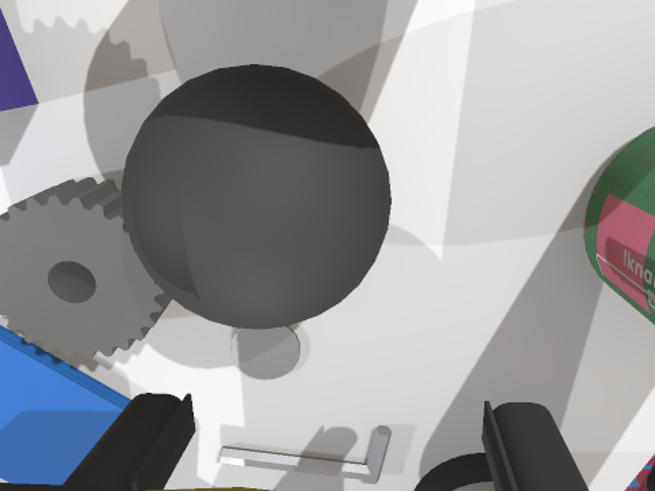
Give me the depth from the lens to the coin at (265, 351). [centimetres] 18.4 centimeters
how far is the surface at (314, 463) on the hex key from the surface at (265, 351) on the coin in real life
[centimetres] 5.4 centimeters
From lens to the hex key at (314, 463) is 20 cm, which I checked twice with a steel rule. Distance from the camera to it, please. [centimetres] 20 centimeters
